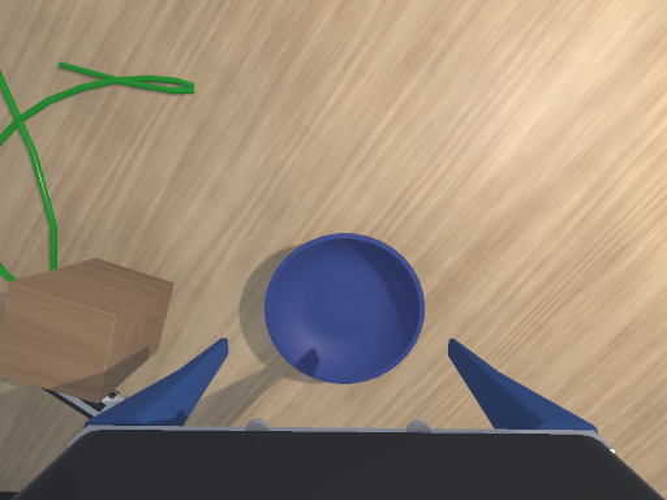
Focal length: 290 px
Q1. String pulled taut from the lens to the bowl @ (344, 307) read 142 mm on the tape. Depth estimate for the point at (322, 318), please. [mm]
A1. About 143 mm

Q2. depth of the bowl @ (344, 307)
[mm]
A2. 142 mm

